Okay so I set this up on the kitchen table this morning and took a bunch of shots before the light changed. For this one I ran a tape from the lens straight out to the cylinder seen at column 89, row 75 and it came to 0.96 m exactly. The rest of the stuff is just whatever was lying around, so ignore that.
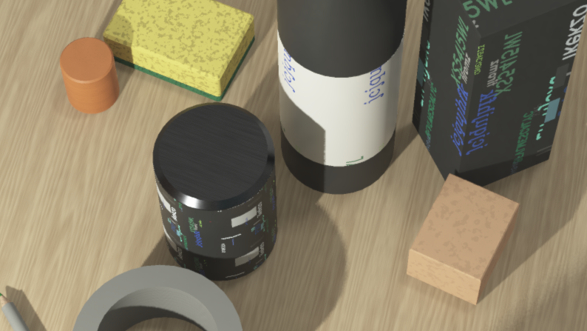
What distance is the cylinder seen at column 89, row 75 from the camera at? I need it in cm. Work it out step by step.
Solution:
Distance: about 96.0 cm (as stated)
No estimate is needed, so the answer is 96.0 cm.
